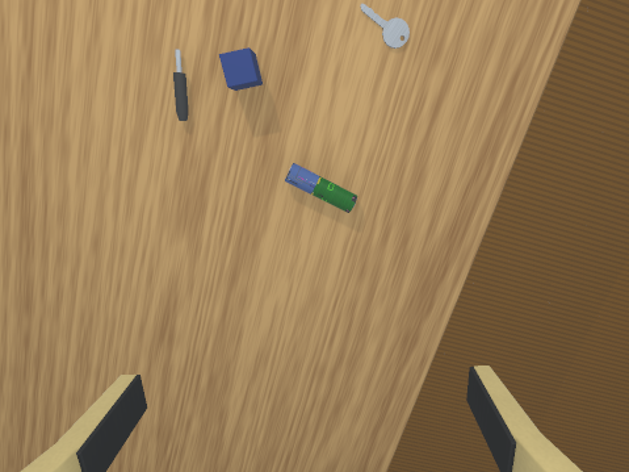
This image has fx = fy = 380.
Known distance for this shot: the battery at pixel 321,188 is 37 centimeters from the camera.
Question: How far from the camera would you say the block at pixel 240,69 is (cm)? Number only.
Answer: 33.2

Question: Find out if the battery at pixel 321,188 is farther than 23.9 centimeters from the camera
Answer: Yes

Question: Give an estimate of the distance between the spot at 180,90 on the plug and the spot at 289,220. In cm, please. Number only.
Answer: 16

